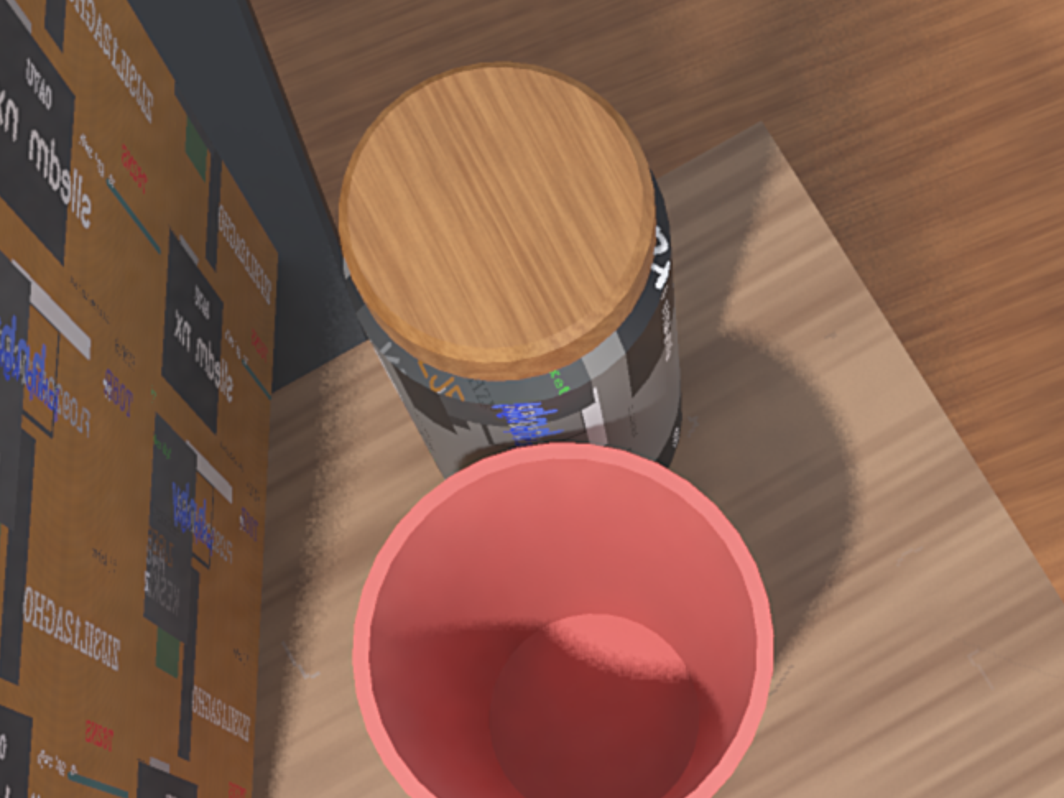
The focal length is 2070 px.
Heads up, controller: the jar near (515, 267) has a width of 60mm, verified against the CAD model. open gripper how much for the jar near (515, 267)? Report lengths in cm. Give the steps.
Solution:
Real size ≈ 6.0 cm (your figure)
So the width is 6.0 cm.
